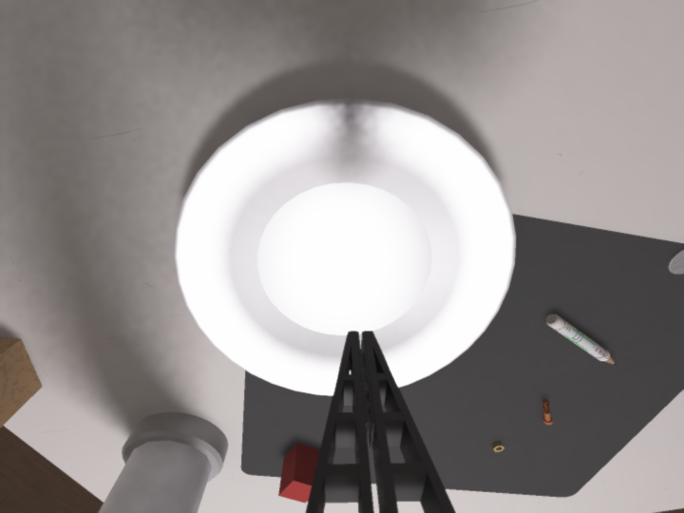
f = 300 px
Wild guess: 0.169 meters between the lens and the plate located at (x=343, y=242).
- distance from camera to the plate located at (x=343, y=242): 0.195 meters.
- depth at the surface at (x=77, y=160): 0.172 meters.
